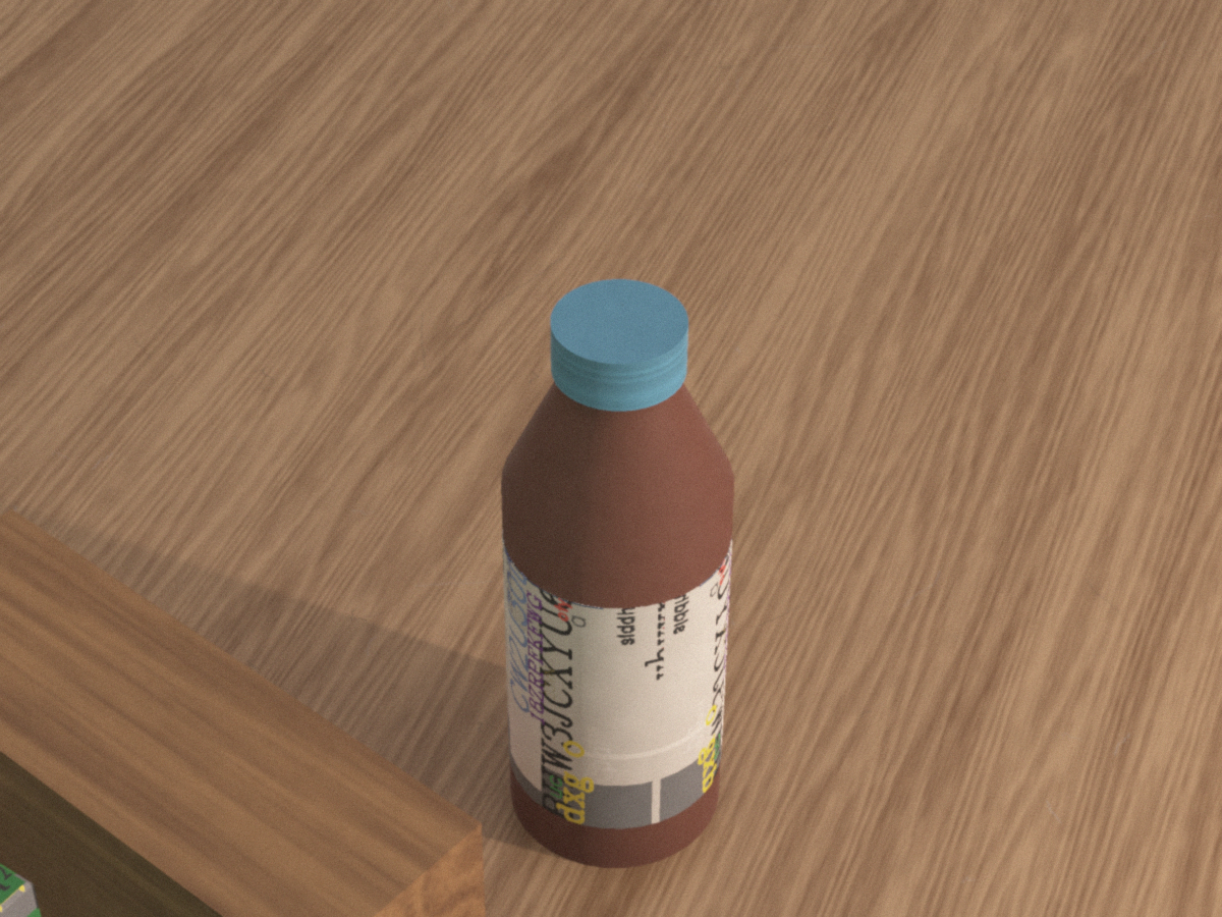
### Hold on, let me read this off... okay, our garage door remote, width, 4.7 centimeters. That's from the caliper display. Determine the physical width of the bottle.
Around 5.2 centimeters.

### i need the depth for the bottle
Around 55.7 centimeters.

